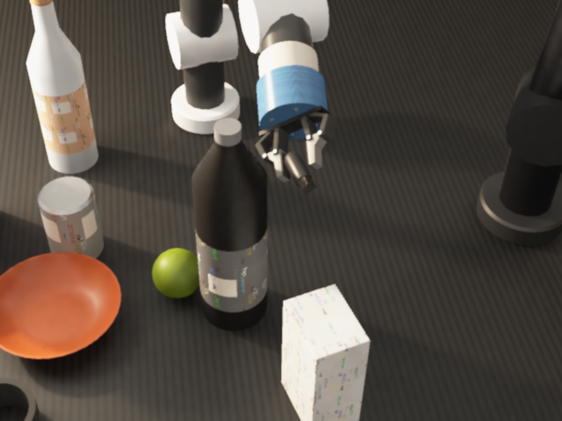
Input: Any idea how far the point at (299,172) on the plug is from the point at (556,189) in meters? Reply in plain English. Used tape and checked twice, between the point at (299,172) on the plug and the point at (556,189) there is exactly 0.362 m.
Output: I get 0.362 m.
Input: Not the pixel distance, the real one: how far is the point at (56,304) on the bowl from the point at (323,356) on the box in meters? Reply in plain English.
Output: 0.34 m
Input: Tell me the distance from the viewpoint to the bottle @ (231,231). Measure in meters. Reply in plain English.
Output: It's 0.814 m away.
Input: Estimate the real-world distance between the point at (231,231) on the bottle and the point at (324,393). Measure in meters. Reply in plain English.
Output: Straight line: 0.171 m.
